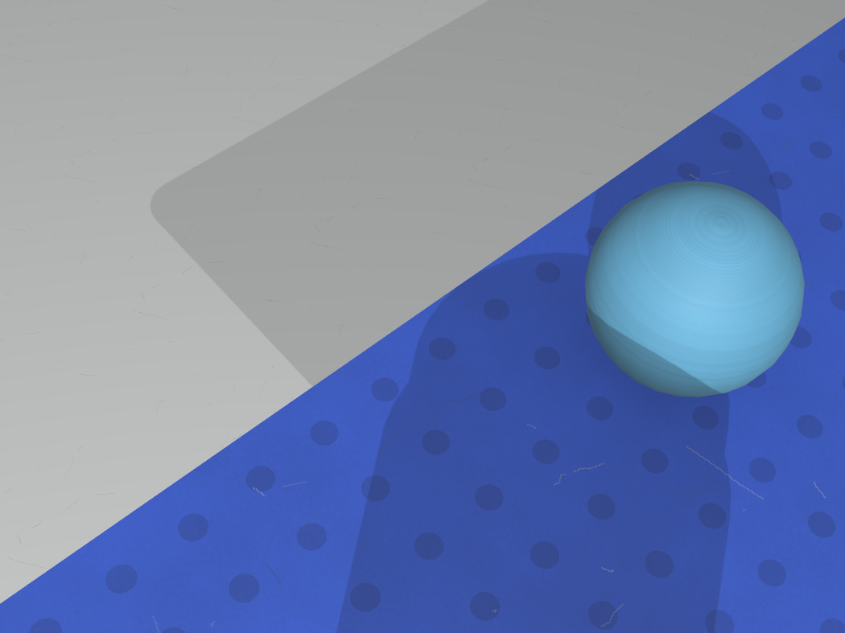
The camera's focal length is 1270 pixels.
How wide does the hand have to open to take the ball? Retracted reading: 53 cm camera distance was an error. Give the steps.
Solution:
Distance ≈ 32.1 cm
Opposite edges: (585, 289), (803, 289)
Span in the image = 803 - 585 = 218 px
True span = distance × span in the image / focal length = 32.1 × 218 / 1270 = 5.5 cm
